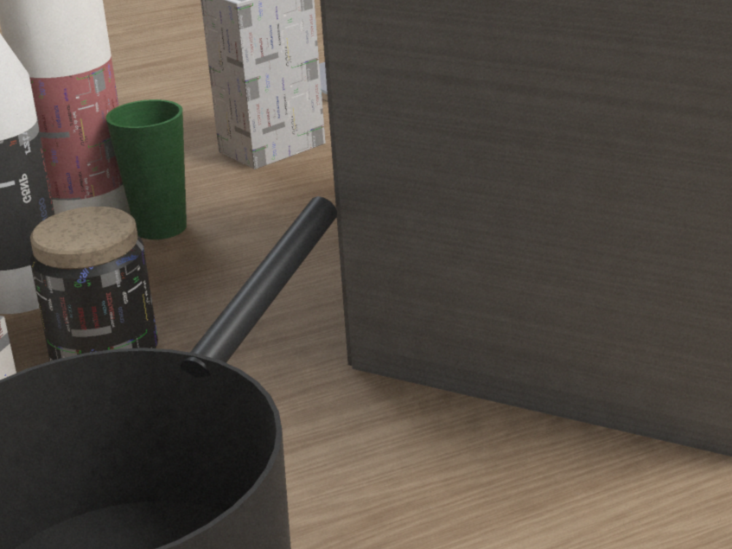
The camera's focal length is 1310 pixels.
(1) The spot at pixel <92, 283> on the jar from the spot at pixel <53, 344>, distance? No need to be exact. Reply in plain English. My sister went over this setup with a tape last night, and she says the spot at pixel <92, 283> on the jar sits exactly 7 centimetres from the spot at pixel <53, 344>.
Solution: Straight line: 7 centimetres.
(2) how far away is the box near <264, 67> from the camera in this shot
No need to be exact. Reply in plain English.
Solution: 130 centimetres from the camera.
